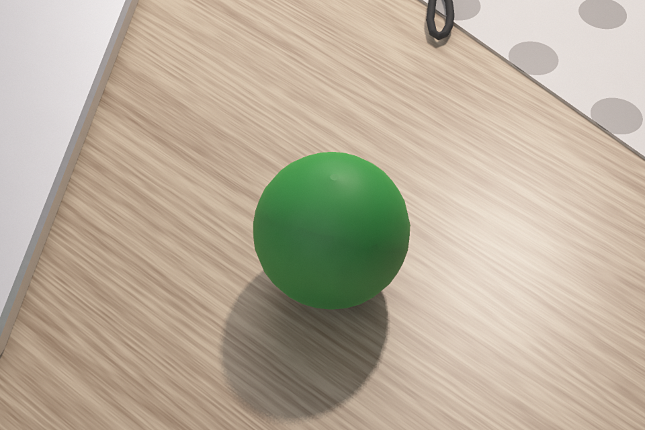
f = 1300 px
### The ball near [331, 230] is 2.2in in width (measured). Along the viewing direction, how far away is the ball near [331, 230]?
17.5in

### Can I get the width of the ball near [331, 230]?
2.2in

